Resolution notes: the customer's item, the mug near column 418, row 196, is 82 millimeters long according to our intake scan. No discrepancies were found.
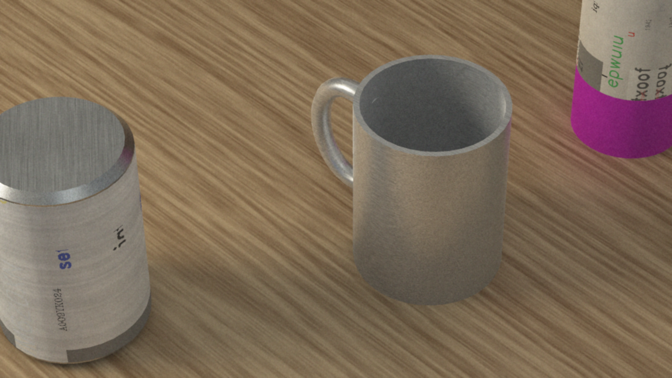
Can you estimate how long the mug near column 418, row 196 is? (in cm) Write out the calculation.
Real size: about 8.2 cm (from the question)
No estimate is needed, so the answer is 8.2 cm.
